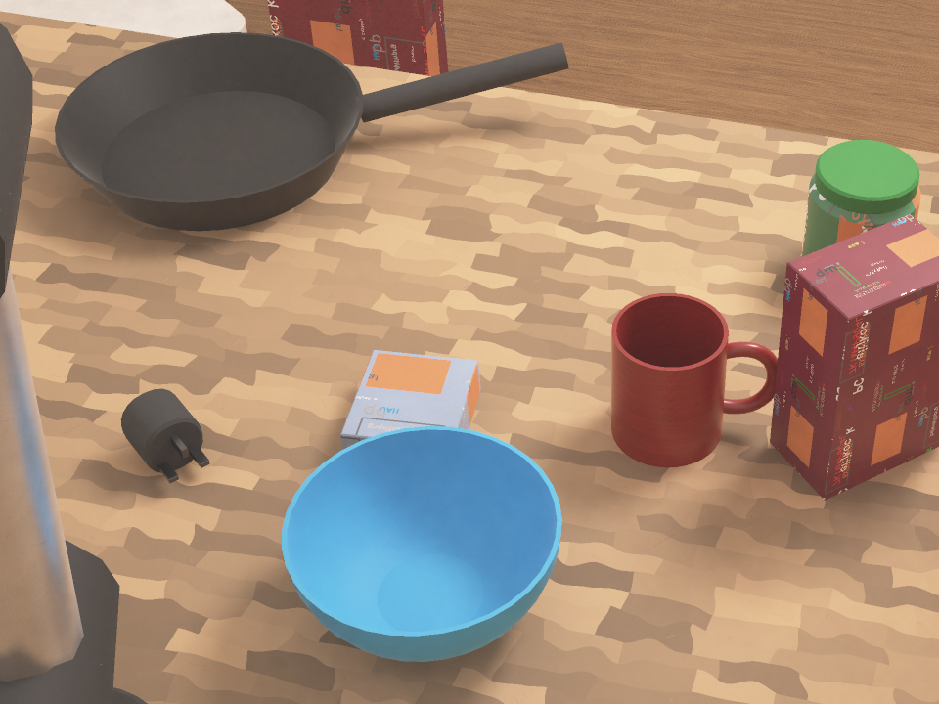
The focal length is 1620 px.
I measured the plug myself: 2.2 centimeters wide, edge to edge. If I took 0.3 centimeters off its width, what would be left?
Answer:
1.9 centimeters
